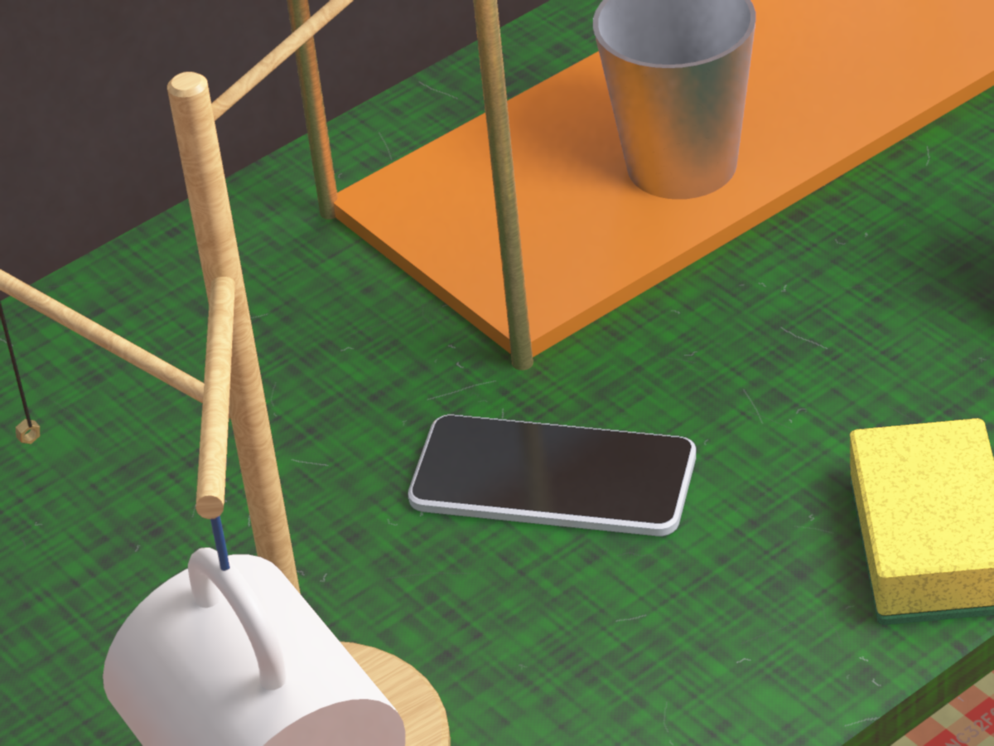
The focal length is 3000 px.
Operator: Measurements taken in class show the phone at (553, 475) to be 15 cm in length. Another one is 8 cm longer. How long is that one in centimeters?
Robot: 23 cm
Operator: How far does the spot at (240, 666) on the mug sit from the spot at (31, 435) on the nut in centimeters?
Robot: 30 cm
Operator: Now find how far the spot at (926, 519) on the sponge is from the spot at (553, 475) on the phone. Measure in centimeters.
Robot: 21.2 cm
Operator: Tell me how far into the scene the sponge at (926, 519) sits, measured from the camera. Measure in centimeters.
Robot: 154.9 cm
